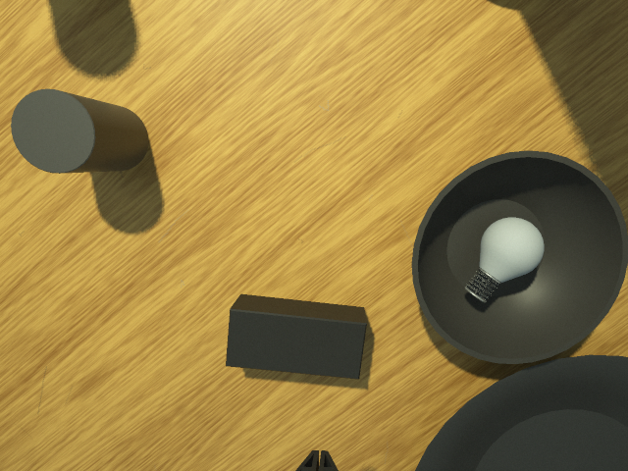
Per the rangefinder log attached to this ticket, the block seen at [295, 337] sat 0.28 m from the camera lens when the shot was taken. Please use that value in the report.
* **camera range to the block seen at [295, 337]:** 0.28 m
